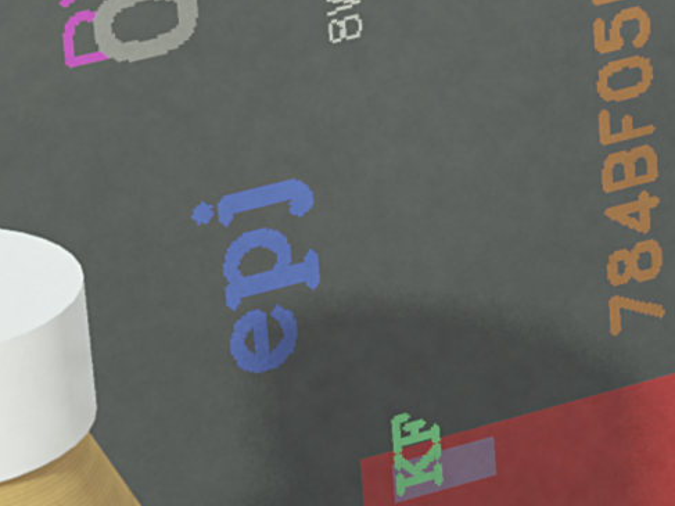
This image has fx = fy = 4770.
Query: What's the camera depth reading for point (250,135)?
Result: 0.517 meters
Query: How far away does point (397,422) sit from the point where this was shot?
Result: 0.537 meters
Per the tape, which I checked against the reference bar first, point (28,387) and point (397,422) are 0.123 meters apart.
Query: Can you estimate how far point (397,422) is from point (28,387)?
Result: 0.123 meters
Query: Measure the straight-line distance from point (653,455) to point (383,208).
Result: 0.05 meters
